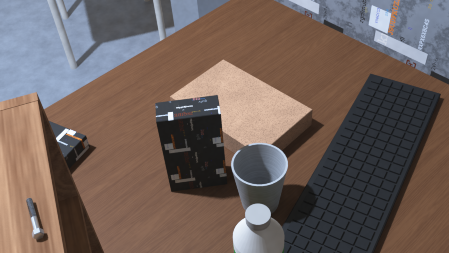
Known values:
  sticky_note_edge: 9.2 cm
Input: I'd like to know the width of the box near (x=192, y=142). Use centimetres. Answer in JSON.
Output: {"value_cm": 9}
